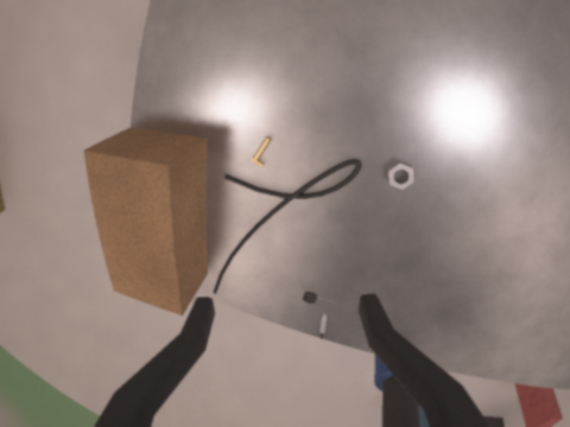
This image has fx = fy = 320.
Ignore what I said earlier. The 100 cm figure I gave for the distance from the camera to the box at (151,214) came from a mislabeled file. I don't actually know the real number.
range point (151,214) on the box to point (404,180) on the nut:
27 cm
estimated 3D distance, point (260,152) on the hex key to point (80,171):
125 cm
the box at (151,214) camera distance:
31 cm
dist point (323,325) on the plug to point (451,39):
40 cm
